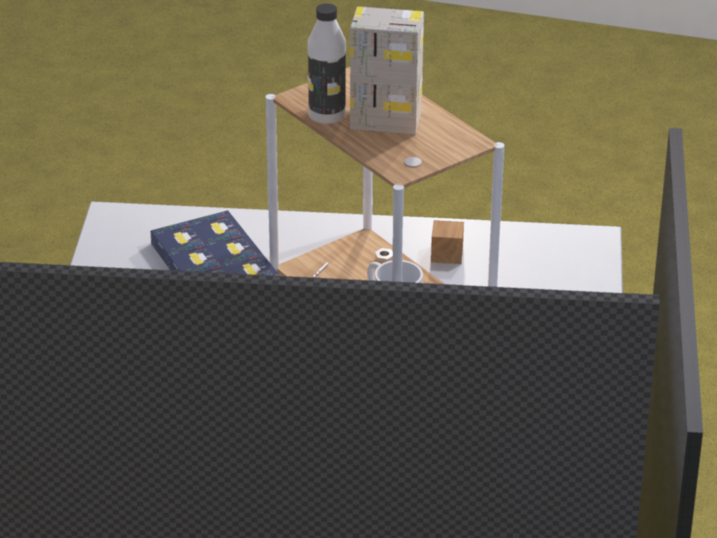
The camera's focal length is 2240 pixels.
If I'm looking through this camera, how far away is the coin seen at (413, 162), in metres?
around 3.17 m

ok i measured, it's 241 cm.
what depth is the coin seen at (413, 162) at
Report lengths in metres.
2.41 m

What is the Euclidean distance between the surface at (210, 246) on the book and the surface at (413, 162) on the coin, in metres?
around 0.36 m

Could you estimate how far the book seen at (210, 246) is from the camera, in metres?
around 2.66 m

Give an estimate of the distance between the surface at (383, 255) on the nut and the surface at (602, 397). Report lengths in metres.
around 0.55 m

